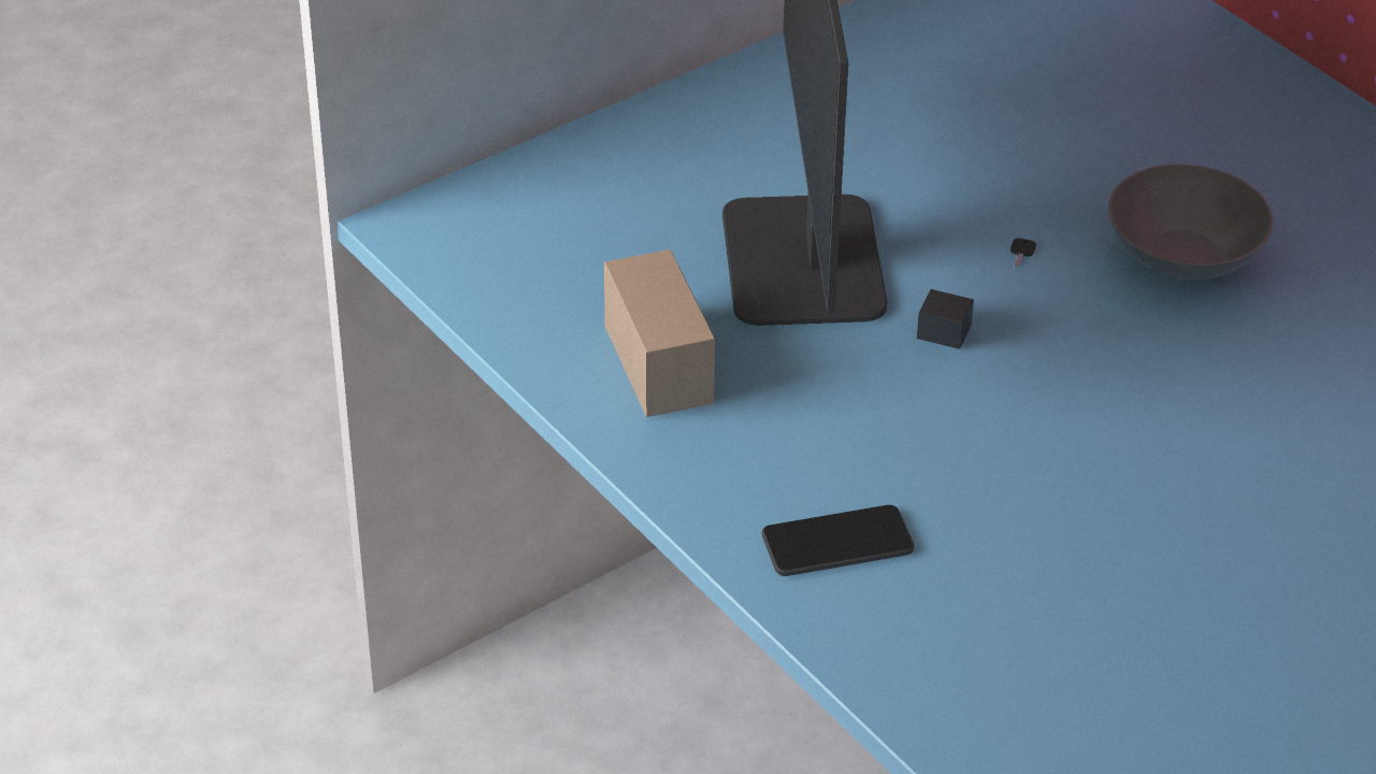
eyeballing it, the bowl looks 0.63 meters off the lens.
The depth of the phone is 2.92 meters.
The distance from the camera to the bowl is 3.31 meters.
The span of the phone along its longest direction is 0.14 meters.
